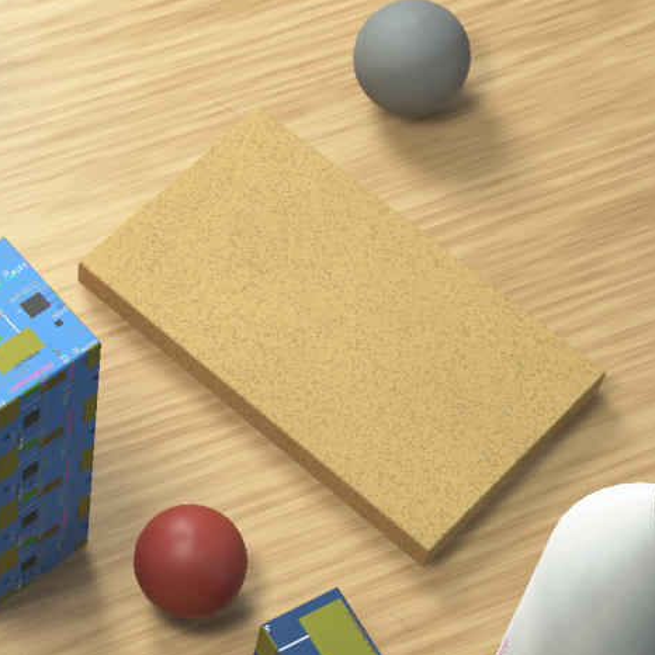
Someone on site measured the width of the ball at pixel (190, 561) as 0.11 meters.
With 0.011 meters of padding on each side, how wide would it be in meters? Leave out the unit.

0.132

